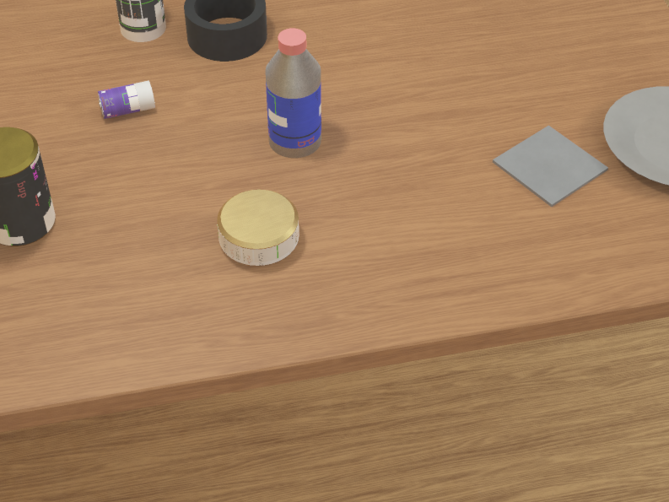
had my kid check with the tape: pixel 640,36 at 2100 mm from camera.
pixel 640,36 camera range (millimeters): 2100
